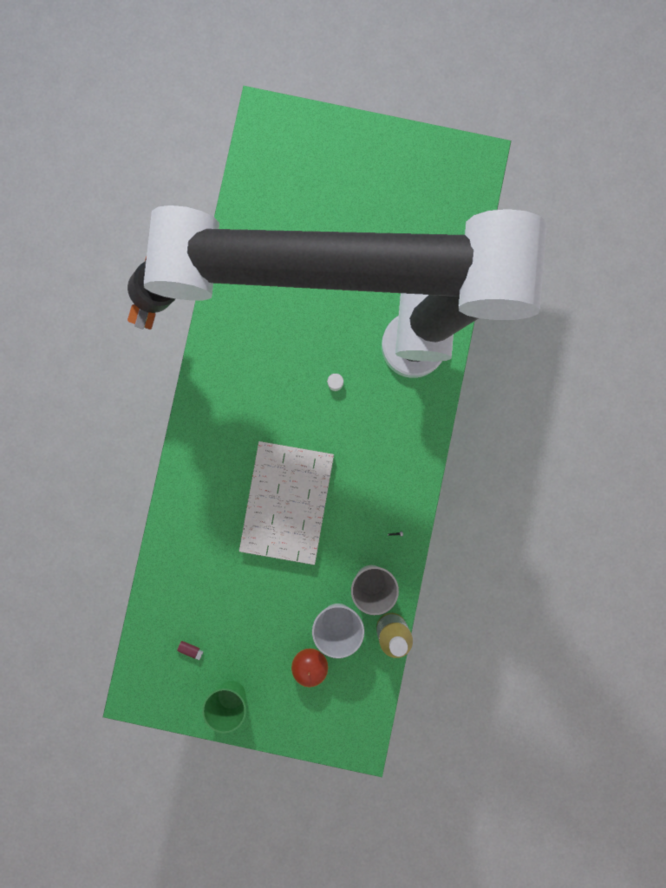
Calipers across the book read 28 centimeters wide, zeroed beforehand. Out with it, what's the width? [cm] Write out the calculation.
True size ≈ 28.0 cm (your figure)
So the width is 28.0 cm.
